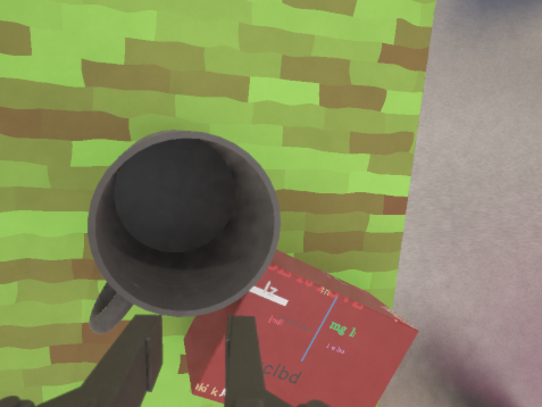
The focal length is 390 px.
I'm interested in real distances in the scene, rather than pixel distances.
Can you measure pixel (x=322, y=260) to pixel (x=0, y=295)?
8.7 in
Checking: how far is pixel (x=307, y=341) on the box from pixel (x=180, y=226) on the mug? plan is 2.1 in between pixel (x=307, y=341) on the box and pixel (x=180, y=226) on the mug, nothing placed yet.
4.3 in
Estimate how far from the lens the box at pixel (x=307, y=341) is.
9.3 in
